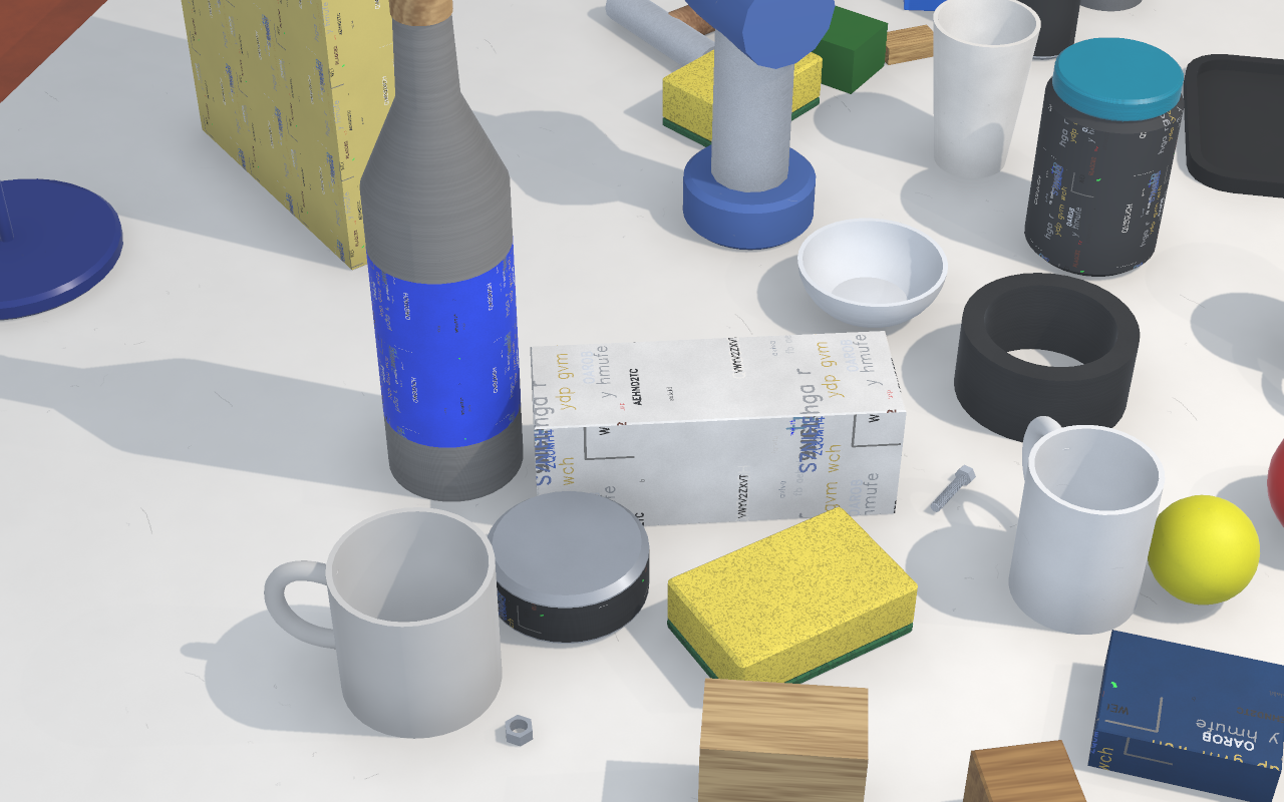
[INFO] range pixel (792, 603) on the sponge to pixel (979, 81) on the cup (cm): 44.7
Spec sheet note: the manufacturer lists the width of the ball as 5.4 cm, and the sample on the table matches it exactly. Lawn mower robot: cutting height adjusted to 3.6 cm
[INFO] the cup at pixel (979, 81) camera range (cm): 130.9
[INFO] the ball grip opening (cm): 5.4
